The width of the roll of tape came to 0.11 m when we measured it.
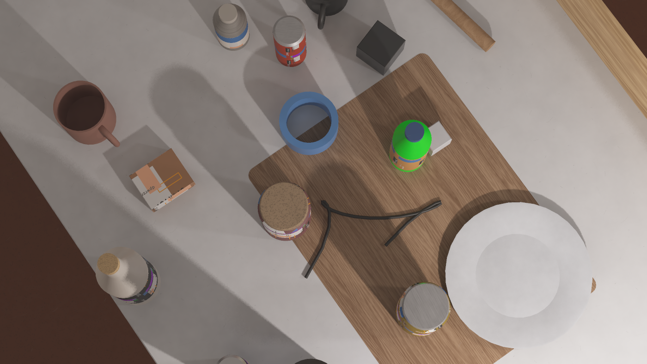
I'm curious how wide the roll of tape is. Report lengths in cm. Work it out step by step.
Actual span ≈ 11.0 cm, as given
Answer: 11.0 cm
